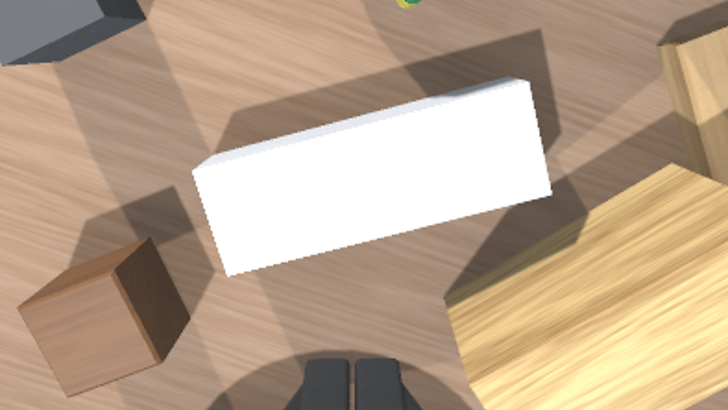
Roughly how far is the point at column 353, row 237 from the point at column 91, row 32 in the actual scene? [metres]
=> Roughly 0.1 m.
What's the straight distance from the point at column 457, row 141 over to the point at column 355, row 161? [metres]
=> Roughly 0.031 m.
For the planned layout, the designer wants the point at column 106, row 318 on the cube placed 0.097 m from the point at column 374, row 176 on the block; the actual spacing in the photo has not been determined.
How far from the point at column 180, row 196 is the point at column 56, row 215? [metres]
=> Roughly 0.045 m.
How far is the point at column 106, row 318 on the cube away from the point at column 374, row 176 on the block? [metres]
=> Roughly 0.094 m.
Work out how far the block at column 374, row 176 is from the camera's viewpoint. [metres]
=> Roughly 0.186 m.
